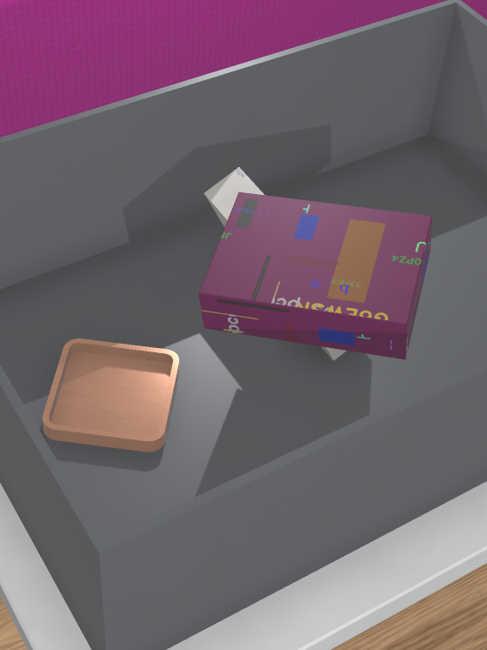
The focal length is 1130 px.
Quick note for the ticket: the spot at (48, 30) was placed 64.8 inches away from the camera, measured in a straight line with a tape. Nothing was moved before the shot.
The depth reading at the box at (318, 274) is 42.5 inches.
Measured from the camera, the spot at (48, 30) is 64.8 inches away.
